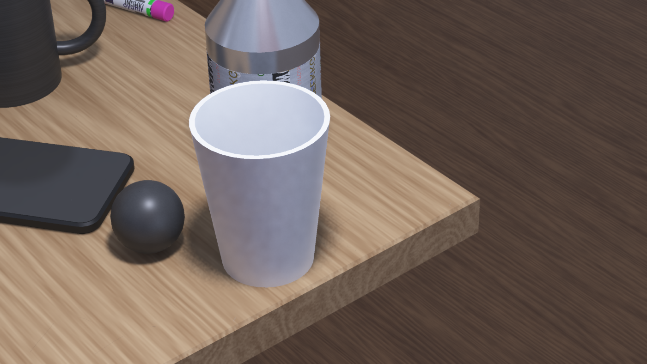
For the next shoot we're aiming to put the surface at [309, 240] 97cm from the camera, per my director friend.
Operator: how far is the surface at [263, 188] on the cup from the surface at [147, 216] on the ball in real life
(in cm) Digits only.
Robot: 8.7
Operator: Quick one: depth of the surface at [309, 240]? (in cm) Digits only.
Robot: 78
